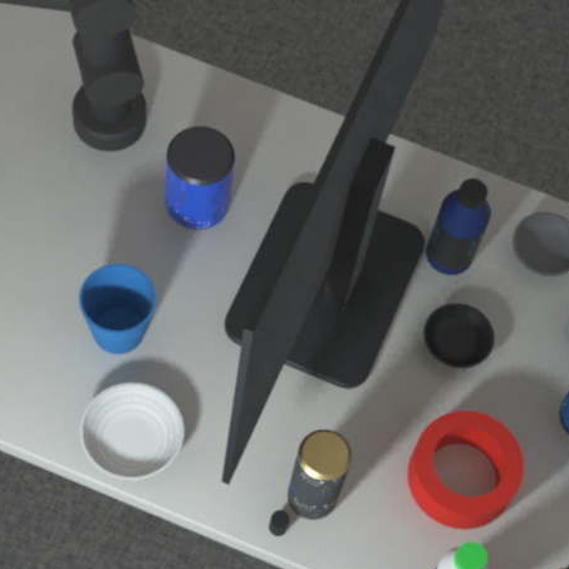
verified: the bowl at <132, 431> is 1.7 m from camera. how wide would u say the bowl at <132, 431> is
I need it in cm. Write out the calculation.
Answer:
Depth ≈ 170.0 cm, as given
Endpoints: (81, 432), (182, 432)
Size in the image = 182 − 81 = 101 px
Focal length ≈ 1620 px
Physical size = depth × size in the image ÷ focal length = 170.0 × 101 ÷ 1620 = 10.6 cm
